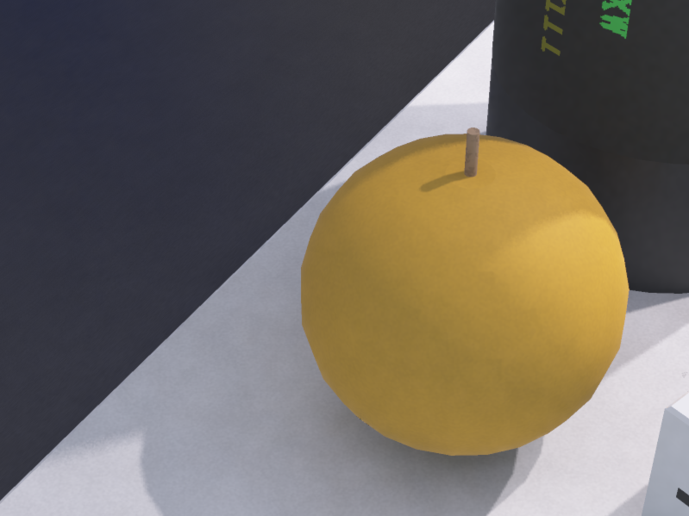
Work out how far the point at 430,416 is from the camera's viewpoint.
262 mm
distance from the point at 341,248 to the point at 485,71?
162 mm
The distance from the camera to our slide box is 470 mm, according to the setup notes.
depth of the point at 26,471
1107 mm
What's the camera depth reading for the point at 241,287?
336 mm
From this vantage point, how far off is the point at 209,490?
286 mm
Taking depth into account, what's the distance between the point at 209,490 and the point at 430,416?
55 mm
